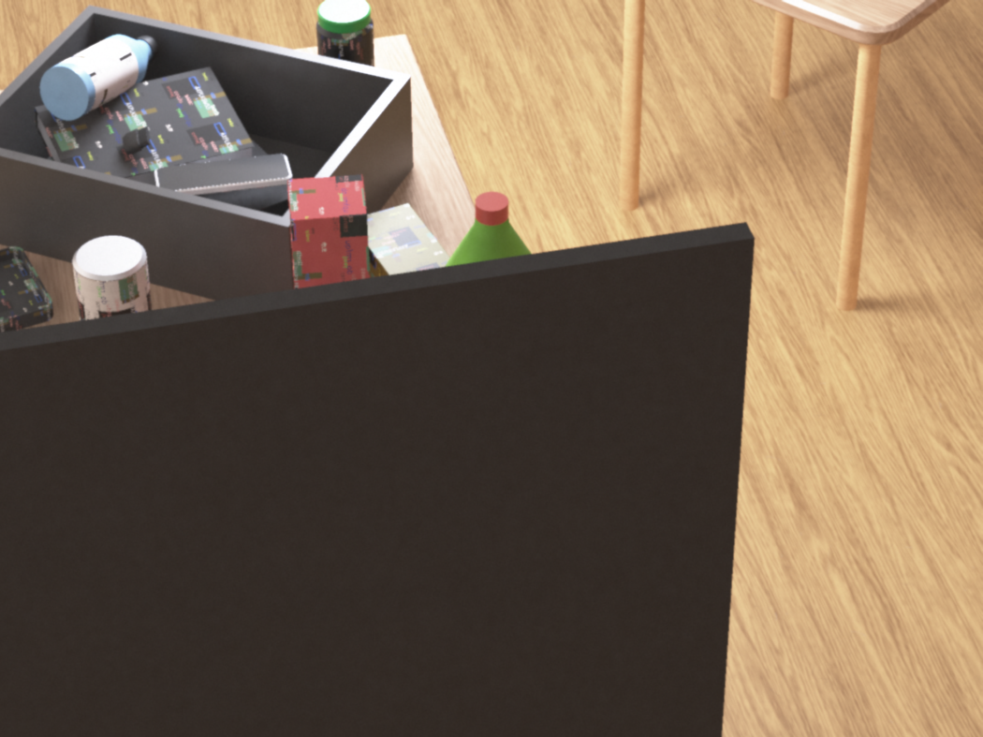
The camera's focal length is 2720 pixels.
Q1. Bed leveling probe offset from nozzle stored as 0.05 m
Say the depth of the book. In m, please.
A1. 2.95 m.

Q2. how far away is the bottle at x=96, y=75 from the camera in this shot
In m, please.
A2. 2.91 m.

